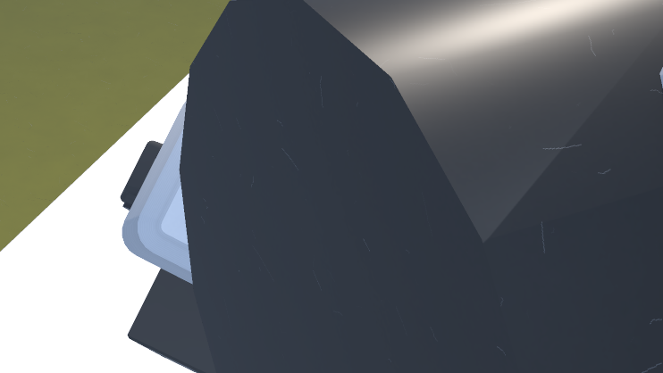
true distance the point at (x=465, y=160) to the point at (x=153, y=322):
0.306 metres.
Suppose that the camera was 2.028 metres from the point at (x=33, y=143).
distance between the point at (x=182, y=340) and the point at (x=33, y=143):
1.615 metres.
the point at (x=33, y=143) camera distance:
2.028 metres.
